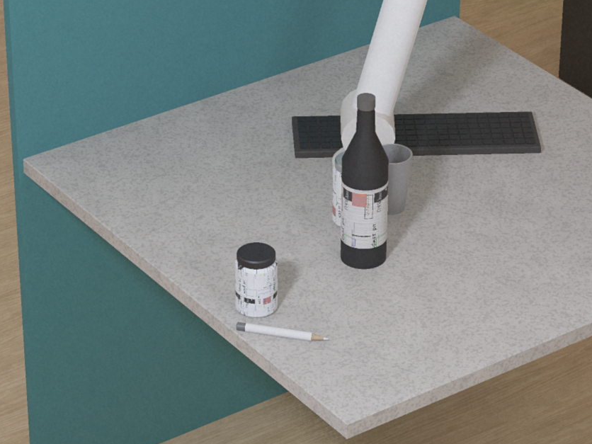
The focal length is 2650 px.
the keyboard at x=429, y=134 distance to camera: 4.7 m
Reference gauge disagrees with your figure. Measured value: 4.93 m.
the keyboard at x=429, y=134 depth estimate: 4.93 m
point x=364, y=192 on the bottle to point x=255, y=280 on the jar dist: 0.25 m
